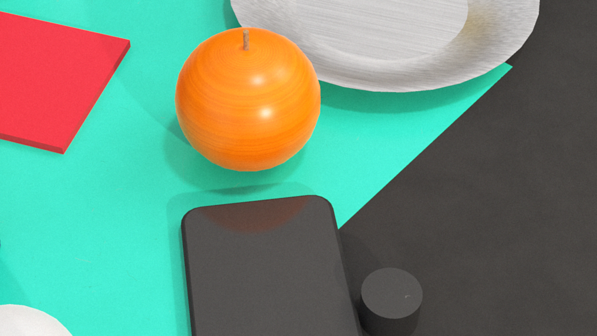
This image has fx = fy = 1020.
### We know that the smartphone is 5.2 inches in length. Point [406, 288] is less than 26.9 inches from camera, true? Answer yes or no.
Yes.

